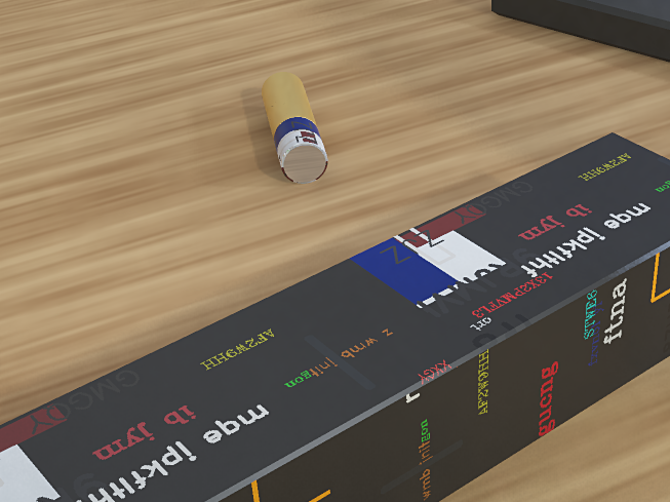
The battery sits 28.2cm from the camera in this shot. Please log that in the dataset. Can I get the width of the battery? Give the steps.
Distance from the camera = 28.2 cm (your figure)
Opposite edges: (272, 133), (314, 121)
Size in the image = sqrt((314 - 272)**2 + (133 - 121)**2) = 44 px
Focal length ~ 1220 px
Real size = distance from the camera * size in the image / focal length = 28.2 * 44 / 1220 = 1.0 cm
